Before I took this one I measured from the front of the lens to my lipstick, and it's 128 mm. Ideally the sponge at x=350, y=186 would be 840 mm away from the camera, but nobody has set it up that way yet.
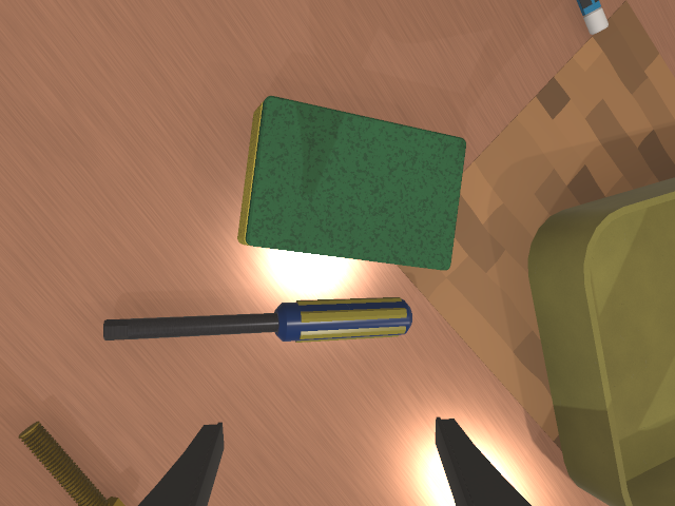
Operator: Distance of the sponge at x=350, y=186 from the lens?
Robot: about 249 mm
